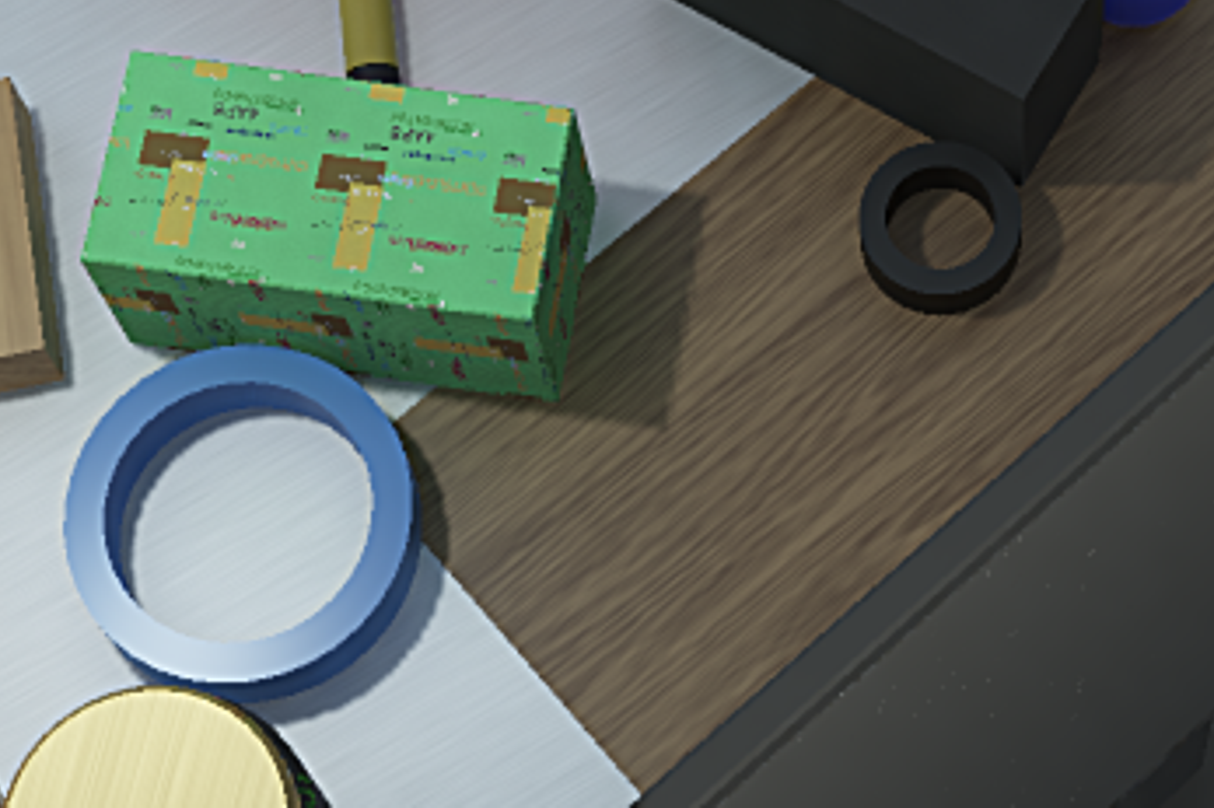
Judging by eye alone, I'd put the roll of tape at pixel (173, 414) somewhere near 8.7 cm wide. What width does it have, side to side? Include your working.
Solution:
Distance from the camera ≈ 115.2 cm
Endpoints: (91, 615), (394, 433)
Span in pixels = √((394 − 91)² + (615 − 433)²) = 353 px
Focal length ≈ 4100 px
Real span = distance from the camera × span in pixels / focal length = 115.2 × 353 / 4100 = 9.9 cm
